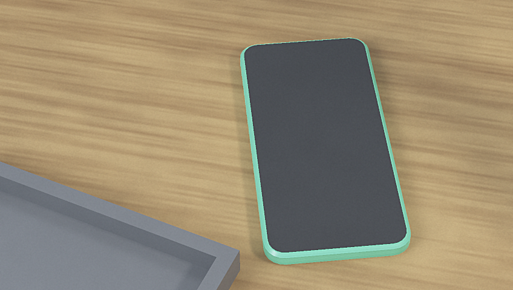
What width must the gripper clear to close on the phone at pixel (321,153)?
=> 68 millimeters
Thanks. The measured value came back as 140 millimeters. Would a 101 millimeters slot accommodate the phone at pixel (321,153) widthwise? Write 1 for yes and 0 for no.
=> 0
